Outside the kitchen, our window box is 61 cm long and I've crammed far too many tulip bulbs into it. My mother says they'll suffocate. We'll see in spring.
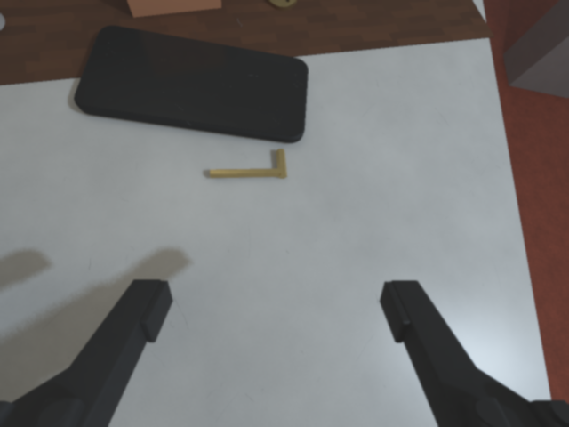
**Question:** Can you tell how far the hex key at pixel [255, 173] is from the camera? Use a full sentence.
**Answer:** The distance from the camera to the hex key at pixel [255, 173] is 18.7 cm.

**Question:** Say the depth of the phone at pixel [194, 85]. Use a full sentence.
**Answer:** Measured from the camera, the phone at pixel [194, 85] is 19.7 cm away.

